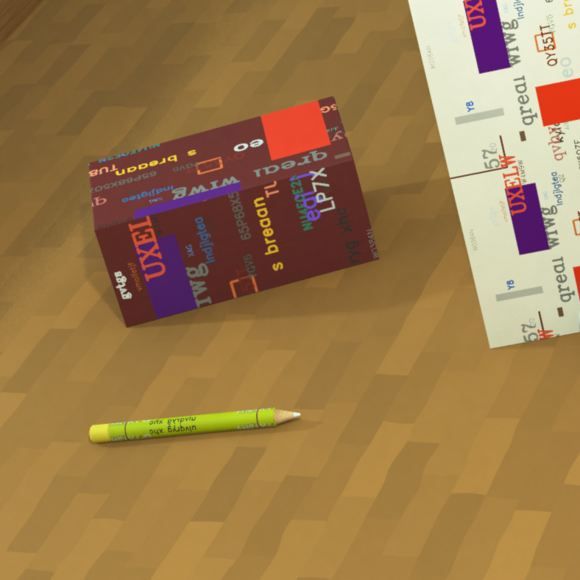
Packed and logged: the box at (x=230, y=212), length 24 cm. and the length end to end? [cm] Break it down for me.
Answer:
Actual size = 24.0 cm, as given
No estimate is needed, so the answer is 24.0 cm.
